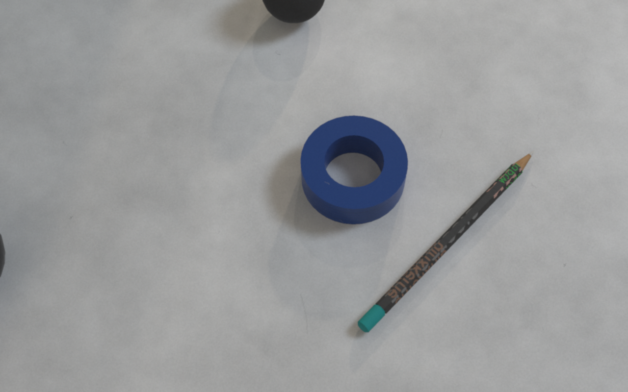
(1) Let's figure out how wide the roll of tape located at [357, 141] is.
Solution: Width-wise, the roll of tape located at [357, 141] comes in at 5.7 centimetres.
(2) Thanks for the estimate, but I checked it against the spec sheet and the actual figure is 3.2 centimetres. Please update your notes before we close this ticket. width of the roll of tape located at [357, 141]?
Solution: The width of the roll of tape located at [357, 141] is 3.2 centimetres.
